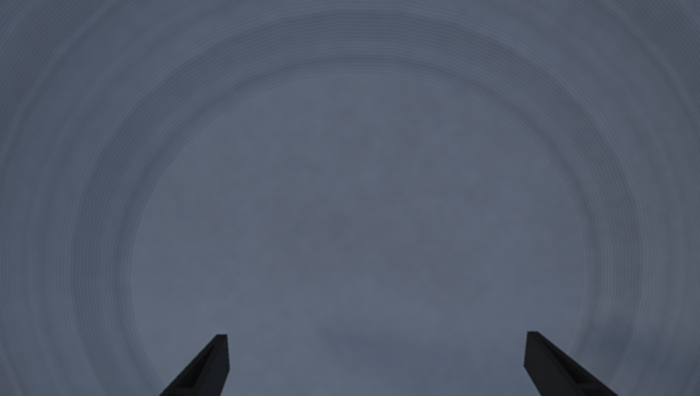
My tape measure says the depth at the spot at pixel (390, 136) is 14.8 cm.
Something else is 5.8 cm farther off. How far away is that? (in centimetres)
20.6 cm
